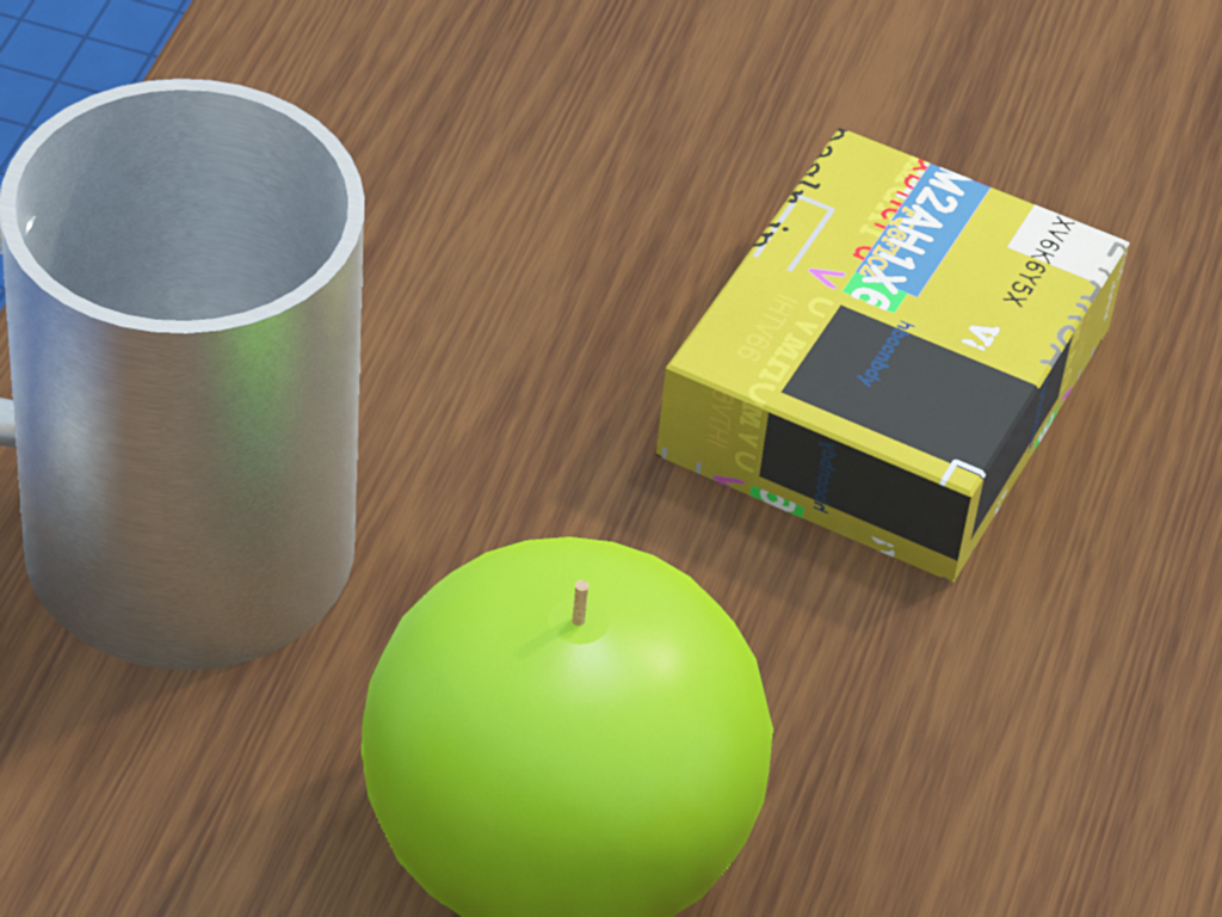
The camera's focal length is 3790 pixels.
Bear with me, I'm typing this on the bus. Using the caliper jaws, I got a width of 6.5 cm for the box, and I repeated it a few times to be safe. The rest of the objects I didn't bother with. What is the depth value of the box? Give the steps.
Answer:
Actual size = 6.5 cm (given)
Endpoints: (730, 279), (1052, 417)
Apparent size = sqrt((1052 - 730)**2 + (417 - 279)**2) = 350 px
Distance from the camera = focal length * actual size / apparent size = 3790 * 6.5 / 350 = 70.4 cm
